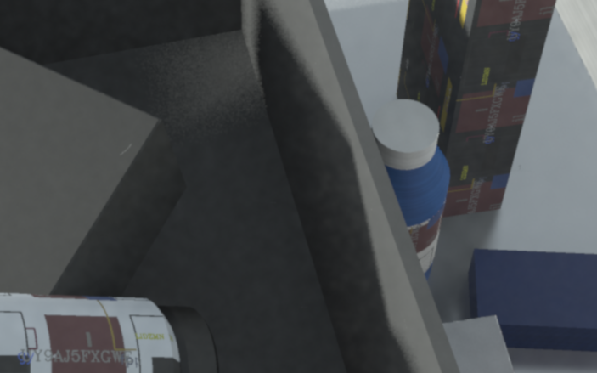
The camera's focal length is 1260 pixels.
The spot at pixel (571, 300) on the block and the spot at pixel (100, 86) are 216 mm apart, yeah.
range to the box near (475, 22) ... 412 mm
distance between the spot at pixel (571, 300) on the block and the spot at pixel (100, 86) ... 216 mm
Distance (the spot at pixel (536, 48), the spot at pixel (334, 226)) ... 92 mm
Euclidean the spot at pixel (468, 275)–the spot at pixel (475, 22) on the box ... 120 mm
